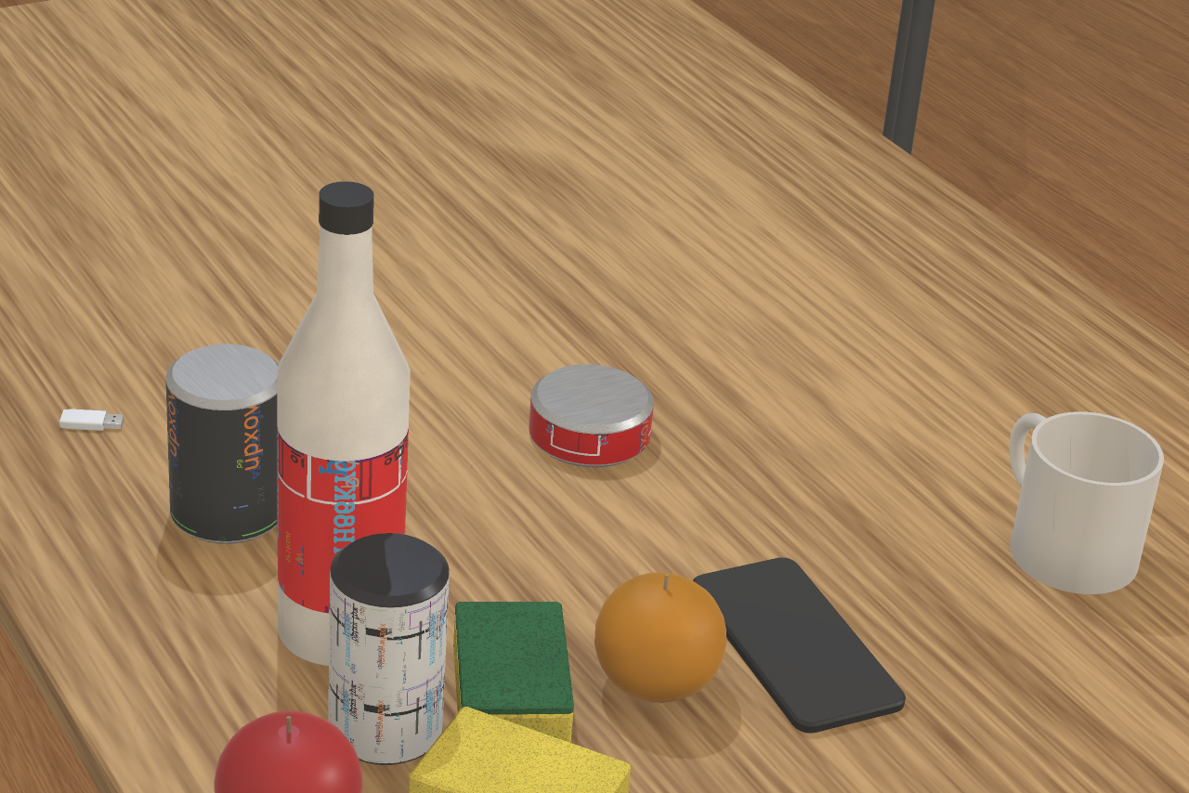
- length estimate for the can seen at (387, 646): 13 centimeters
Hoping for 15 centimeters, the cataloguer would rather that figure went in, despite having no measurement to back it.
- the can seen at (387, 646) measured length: 13 centimeters
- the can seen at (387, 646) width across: 6 centimeters
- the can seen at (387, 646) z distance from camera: 132 centimeters
